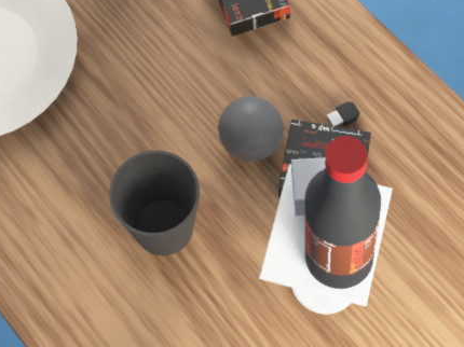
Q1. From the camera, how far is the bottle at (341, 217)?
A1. 102.5 cm

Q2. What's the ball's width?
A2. 6.5 cm

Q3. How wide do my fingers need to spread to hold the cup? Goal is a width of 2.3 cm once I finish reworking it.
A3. 9.4 cm

